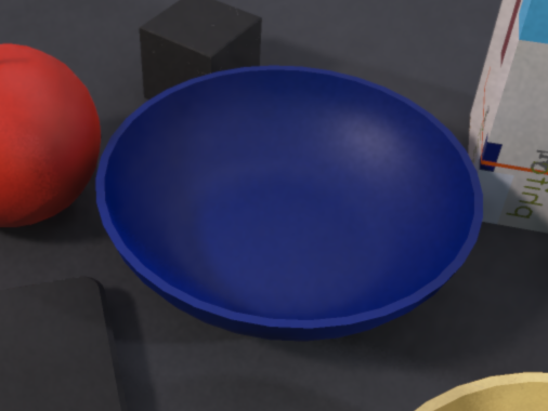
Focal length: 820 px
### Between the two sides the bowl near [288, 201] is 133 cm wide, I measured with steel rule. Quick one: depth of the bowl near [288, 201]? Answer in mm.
about 331 mm

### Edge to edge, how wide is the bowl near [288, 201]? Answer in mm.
That 133 cm doesn't fit this picture. I'd estimate 133 mm.

